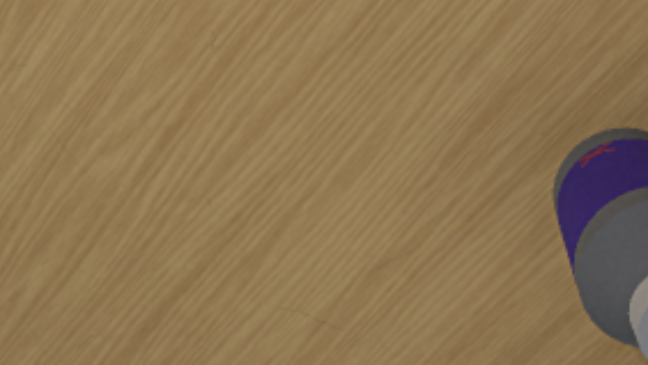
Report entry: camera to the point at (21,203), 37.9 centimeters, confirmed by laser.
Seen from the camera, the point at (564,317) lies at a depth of 35.7 centimeters.
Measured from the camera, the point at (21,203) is 37.9 centimeters away.
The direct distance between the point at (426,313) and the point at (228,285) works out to 9.1 centimeters.
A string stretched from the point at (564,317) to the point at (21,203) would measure 24.7 centimeters.
